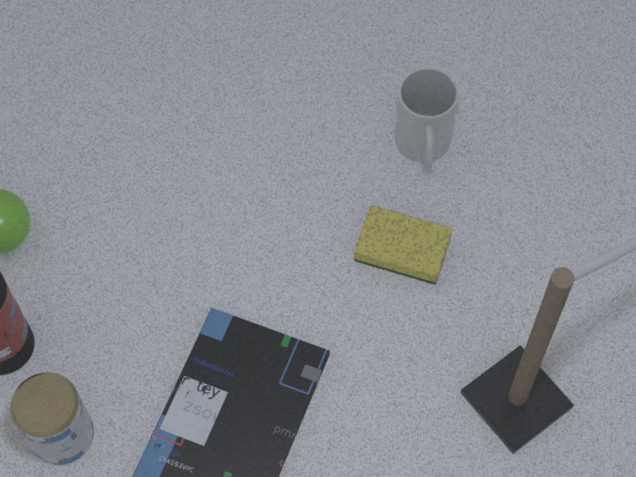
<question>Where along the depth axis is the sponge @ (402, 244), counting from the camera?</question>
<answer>1.58 m</answer>
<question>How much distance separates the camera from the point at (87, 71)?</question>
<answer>1.73 m</answer>
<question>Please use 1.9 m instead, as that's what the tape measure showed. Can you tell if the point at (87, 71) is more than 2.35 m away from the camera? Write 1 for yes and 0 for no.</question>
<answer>0</answer>
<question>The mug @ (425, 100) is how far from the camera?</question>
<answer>1.83 m</answer>
